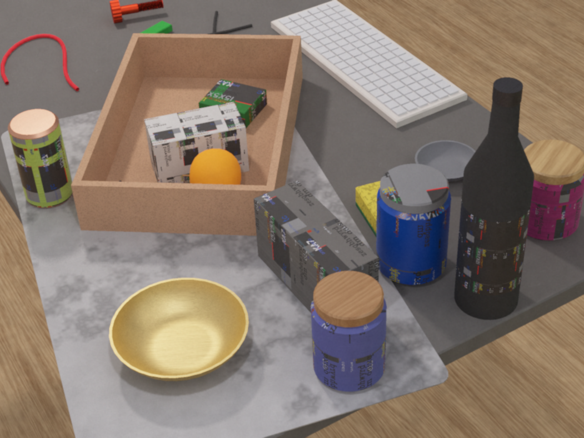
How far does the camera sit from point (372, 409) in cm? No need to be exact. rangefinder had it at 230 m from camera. It looks closer to 232 cm, so I'd double-check that 230 m.
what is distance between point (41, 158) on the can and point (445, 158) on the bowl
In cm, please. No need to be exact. Around 55 cm.
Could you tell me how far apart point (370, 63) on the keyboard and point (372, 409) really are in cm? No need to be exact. Around 93 cm.
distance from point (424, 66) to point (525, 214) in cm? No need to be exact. Around 54 cm.
